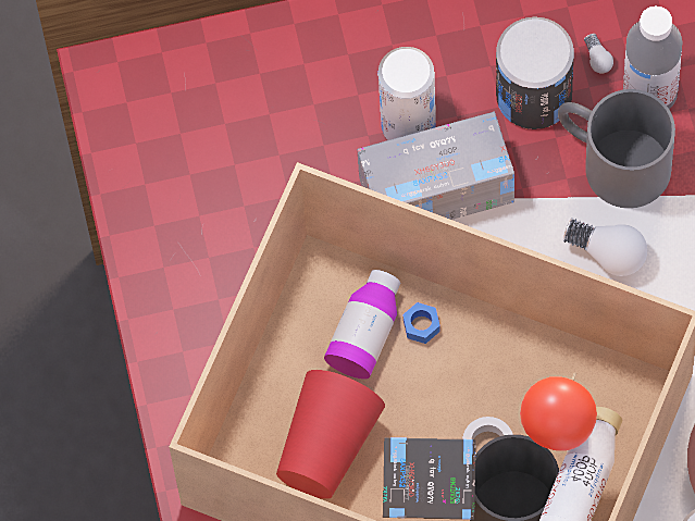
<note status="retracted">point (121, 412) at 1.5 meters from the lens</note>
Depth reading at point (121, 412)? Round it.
5.1 meters.
